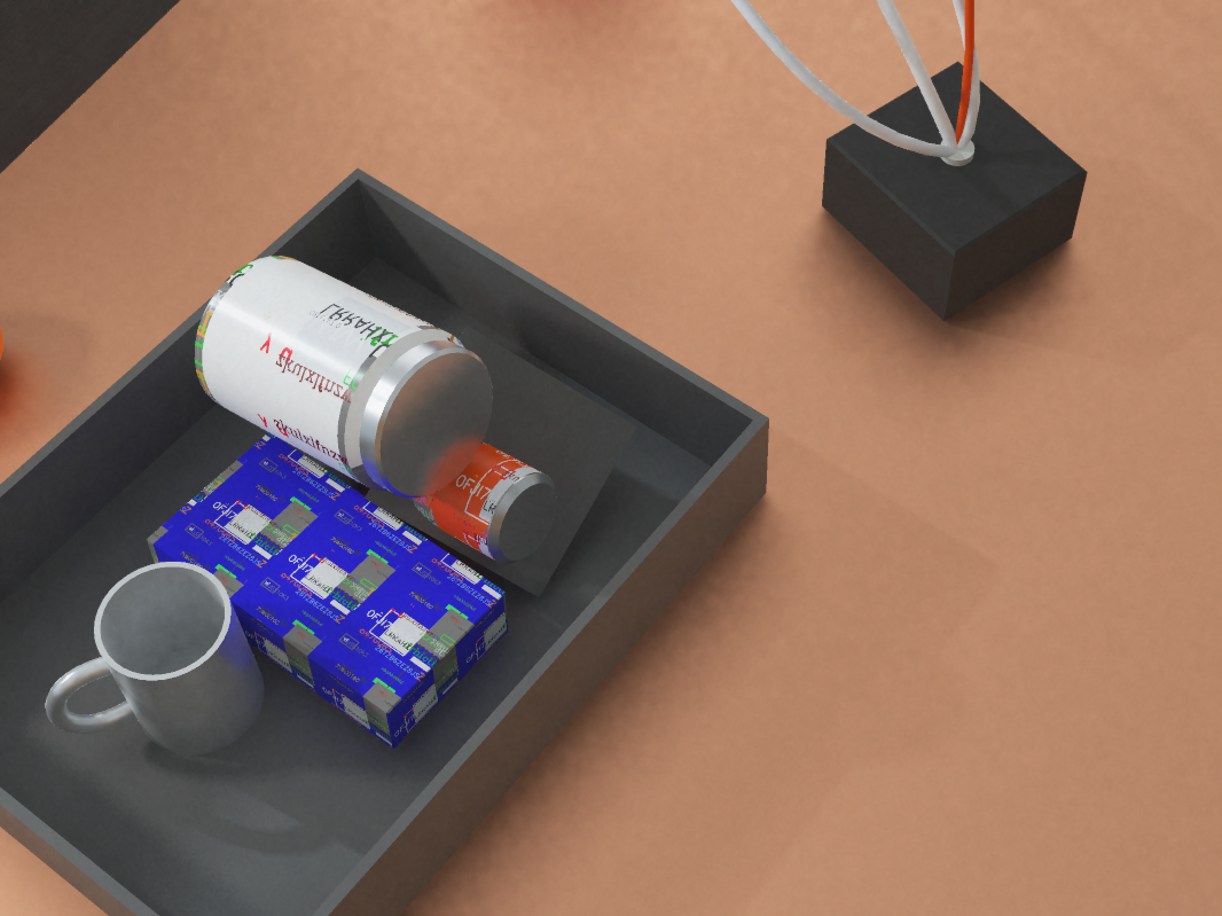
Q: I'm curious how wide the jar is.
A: 3.4 inches
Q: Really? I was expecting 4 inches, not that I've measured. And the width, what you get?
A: 3.4 inches
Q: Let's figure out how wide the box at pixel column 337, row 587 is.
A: 3.9 inches
